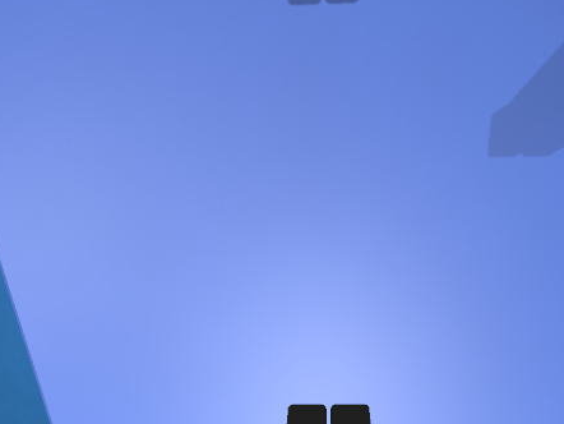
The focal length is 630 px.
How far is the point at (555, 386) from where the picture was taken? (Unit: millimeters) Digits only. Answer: 180
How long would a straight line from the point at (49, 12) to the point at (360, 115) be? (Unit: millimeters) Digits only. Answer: 76
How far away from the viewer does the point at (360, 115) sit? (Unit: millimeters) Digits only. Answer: 151
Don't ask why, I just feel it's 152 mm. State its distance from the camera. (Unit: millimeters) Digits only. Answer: 151
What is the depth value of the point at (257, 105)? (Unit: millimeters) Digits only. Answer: 152
